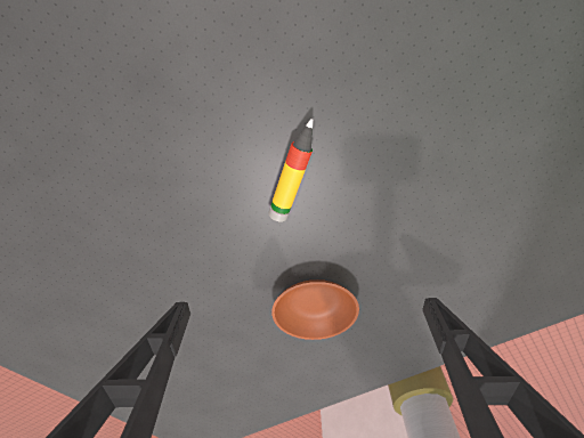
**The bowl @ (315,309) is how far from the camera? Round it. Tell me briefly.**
About 16 inches from the camera.

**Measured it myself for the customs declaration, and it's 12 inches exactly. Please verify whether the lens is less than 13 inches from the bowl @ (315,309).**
yes

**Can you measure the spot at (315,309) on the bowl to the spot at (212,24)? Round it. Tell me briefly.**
9 inches

